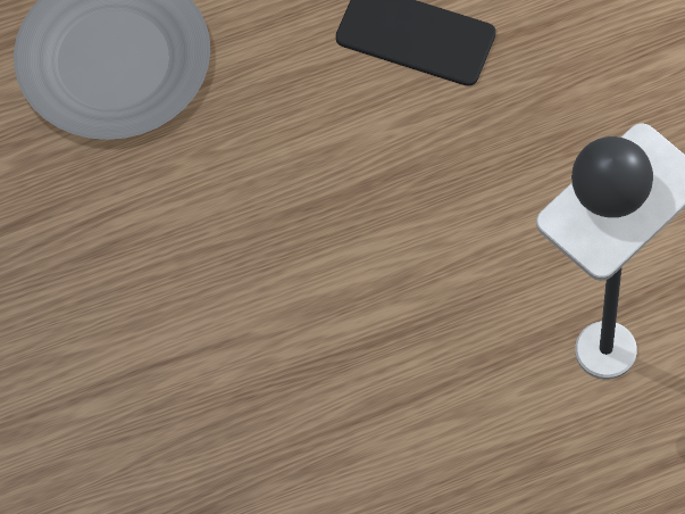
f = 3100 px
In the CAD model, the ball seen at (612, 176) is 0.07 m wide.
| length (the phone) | 0.16 m. |
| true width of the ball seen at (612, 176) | 0.07 m. |
